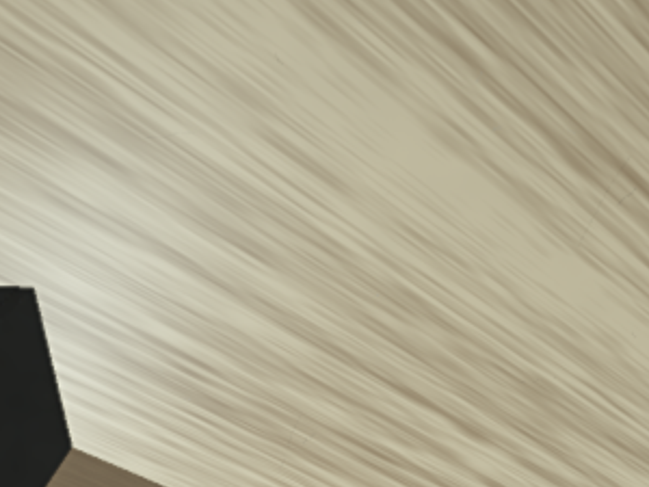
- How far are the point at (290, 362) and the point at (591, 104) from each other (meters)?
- I'd say 0.261 meters.
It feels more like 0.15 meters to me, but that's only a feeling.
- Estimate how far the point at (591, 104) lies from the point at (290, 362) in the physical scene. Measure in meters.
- Roughly 0.261 meters.
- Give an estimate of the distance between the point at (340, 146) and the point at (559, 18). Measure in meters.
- 0.133 meters or so.
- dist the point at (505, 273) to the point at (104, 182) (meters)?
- That's roughly 0.234 meters.
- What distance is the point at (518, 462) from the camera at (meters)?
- About 0.57 meters.
